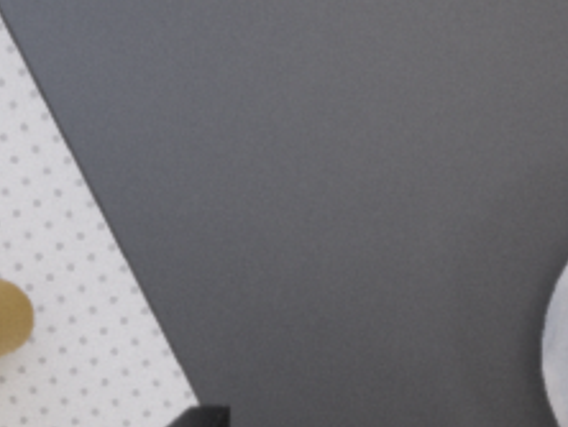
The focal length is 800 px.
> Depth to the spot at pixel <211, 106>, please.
approximately 216 millimetres
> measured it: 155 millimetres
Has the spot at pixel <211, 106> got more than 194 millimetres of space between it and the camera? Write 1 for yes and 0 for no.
0
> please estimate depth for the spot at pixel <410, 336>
approximately 152 millimetres
